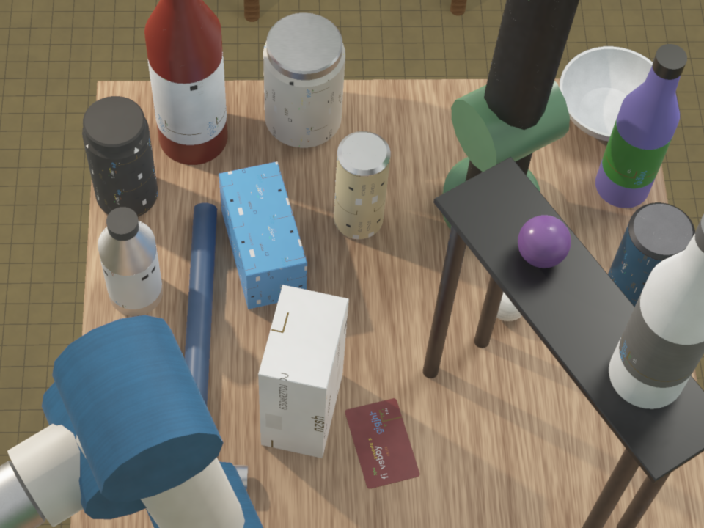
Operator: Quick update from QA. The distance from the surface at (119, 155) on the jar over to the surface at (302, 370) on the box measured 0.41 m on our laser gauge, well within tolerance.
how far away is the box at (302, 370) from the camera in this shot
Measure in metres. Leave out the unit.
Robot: 1.68
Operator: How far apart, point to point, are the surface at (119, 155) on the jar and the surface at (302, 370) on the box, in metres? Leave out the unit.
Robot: 0.41
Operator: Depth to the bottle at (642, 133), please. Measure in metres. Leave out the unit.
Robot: 1.9
